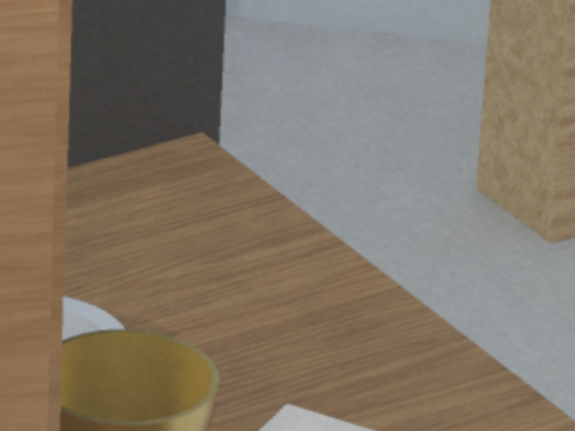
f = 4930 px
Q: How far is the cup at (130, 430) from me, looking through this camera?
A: Looks like 7.8 feet.
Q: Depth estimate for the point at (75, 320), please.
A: I'd say 8.5 feet.
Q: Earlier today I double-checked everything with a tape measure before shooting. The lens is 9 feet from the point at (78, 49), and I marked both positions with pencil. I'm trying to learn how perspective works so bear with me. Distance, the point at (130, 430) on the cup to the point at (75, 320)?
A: It comes to 0.7 feet.
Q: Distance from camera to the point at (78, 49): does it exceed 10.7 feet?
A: No.
